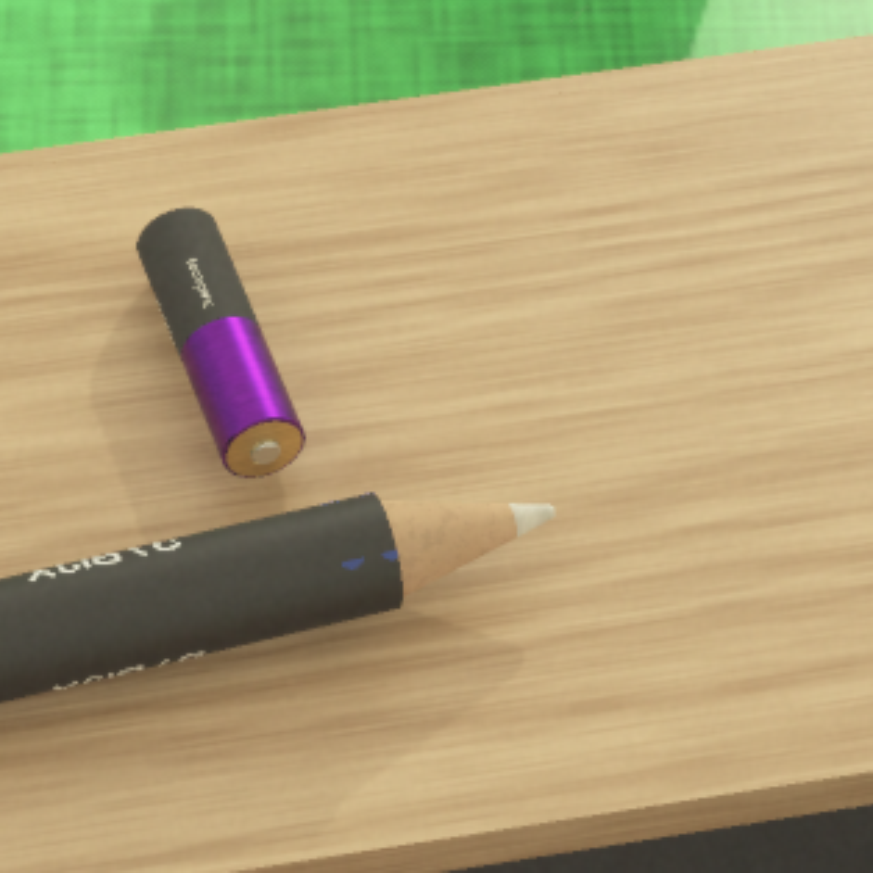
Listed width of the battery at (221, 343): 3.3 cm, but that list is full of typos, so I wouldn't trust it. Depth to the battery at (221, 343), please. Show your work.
Real size: about 1.4 cm
Edges: (181, 358), (258, 326)
Size in pixels = sqrt((258 - 181)^2 + (358 - 326)^2) = 83 px
Focal length: about 5010 px
Depth = focal length * real size / size in pixels = 5010 * 1.4 / 83 = 84.5 cm
